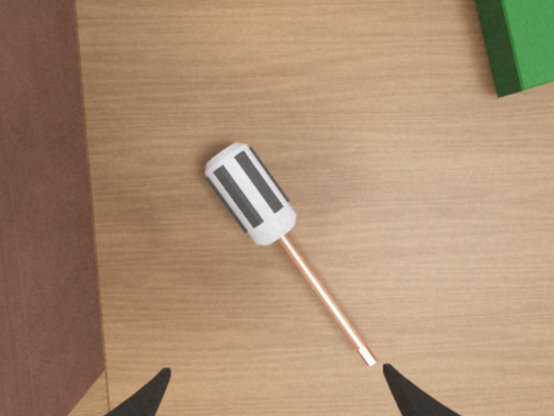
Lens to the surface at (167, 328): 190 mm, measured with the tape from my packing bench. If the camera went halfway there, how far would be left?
95 mm
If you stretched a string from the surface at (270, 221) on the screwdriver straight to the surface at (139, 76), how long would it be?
79 mm
